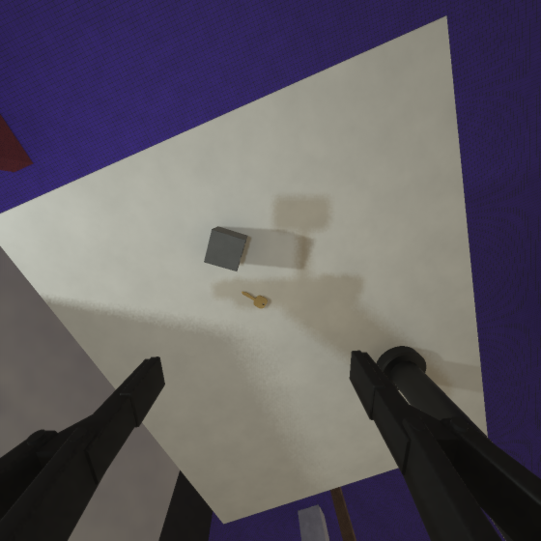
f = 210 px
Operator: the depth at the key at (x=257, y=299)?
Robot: Its depth is about 351 mm.
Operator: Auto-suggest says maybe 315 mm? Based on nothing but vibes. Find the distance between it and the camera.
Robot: Approximately 351 mm.
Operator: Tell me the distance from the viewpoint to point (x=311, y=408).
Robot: It's roughly 432 mm from the lens.
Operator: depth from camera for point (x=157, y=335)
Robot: It's about 364 mm away.
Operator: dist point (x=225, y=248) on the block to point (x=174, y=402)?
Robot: It's about 341 mm.
